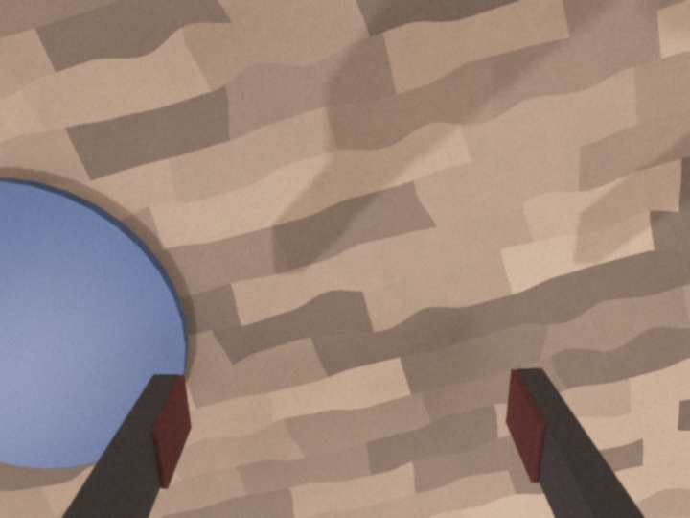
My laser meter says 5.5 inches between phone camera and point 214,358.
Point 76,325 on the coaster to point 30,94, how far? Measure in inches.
2
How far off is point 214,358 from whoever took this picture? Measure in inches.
5.5
